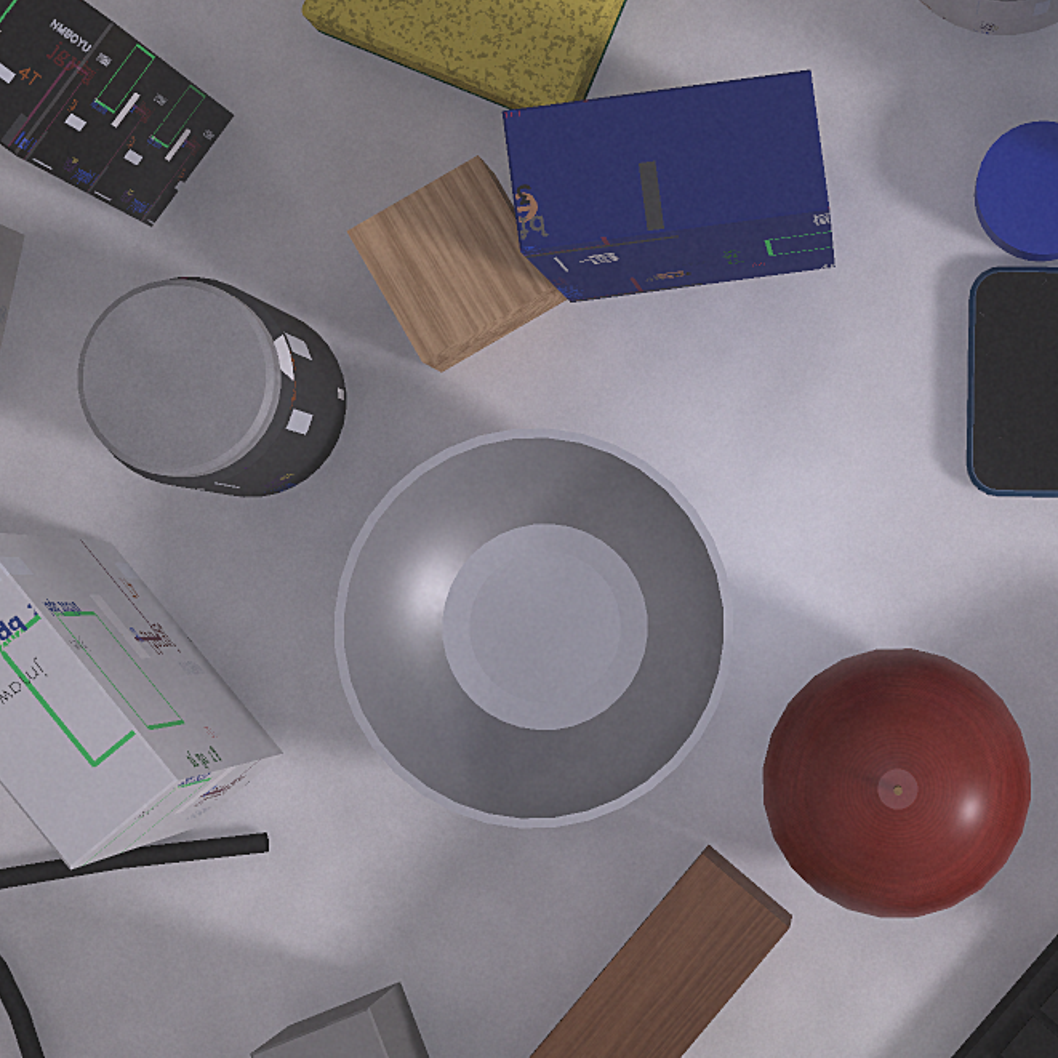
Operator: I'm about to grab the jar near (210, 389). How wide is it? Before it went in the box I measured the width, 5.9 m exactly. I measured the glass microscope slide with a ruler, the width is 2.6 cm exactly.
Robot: I think there's been a mix-up: it looks like 5.9 cm, not 5.9 m.
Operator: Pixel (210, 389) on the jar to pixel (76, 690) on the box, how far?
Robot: About 9.9 cm.
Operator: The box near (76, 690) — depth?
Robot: About 92 cm.
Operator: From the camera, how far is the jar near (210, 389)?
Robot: About 96.6 cm.
